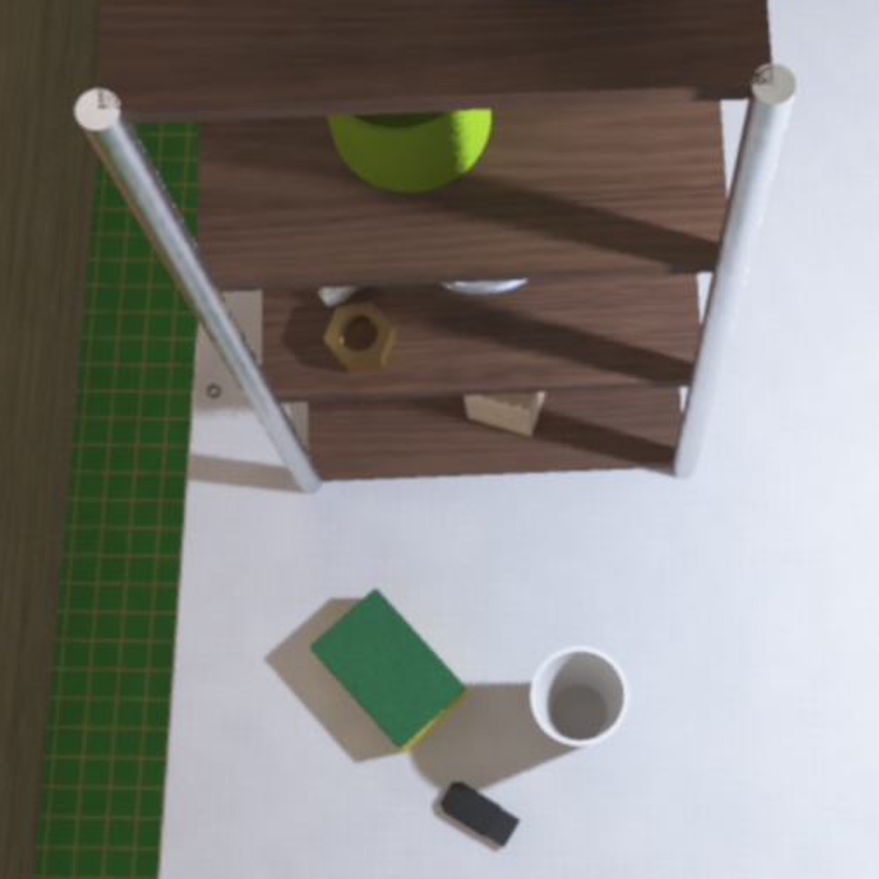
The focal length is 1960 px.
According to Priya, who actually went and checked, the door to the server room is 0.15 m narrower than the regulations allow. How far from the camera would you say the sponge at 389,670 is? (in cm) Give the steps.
True span ≈ 6.2 cm
Opposite edges: (356, 699), (422, 640)
Span in pixels = √((422 - 356)² + (699 - 640)²) = 89 px
Depth = focal length · true span / span in pixels = 1960 · 6.2 / 89 = 136.5 cm
